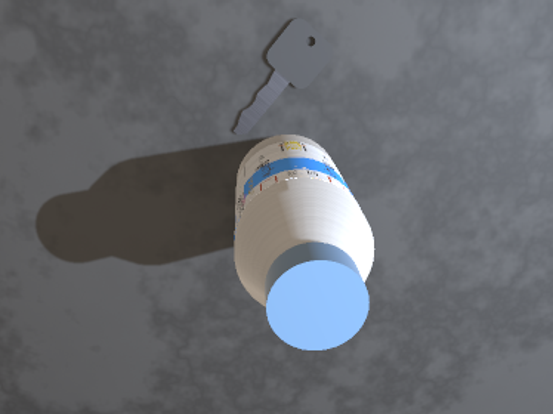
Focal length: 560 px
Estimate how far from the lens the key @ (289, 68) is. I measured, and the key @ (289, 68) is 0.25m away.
0.25m
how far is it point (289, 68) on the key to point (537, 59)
0.113m
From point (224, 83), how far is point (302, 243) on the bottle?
0.112m
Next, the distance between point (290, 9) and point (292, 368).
0.185m
